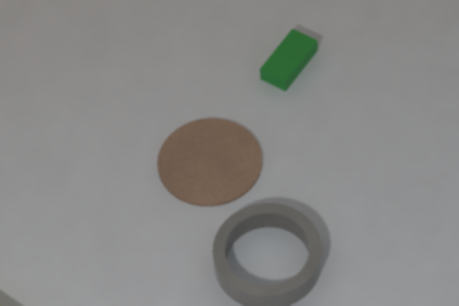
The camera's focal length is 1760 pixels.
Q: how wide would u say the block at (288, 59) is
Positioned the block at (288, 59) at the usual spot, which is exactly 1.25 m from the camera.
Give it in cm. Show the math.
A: Distance from the camera = 125.0 cm (from the question)
Edges: (276, 49), (302, 70)
Span in the image = √((302 - 276)² + (70 - 49)²) = 33 px
True span = distance from the camera · span in the image / focal length = 125.0 · 33 / 1760 = 2.3 cm
